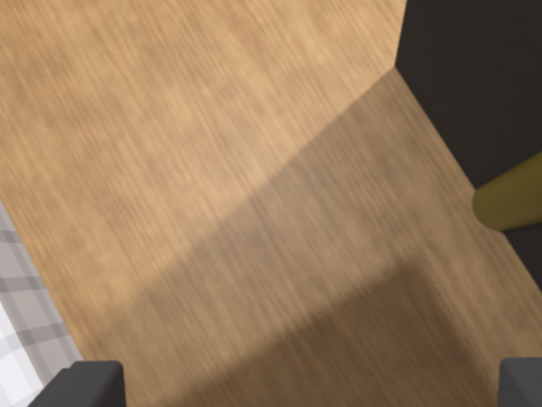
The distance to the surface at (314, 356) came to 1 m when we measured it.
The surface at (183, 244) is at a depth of 1.05 m.
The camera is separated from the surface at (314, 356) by 1 m.
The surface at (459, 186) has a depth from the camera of 0.991 m.
